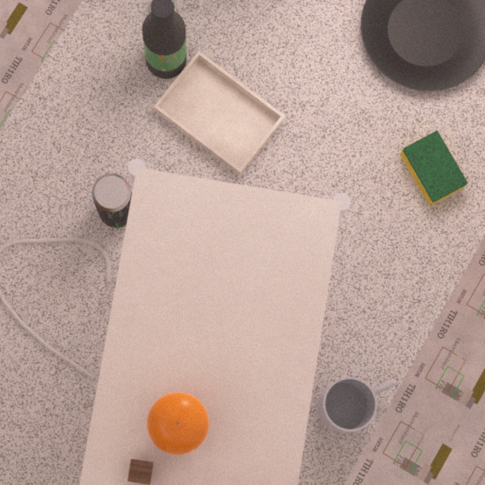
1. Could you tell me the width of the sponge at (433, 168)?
Around 0.06 meters
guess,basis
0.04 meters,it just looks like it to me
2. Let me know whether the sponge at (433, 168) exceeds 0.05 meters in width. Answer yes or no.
Yes
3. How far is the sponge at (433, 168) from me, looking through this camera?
Around 1.91 meters
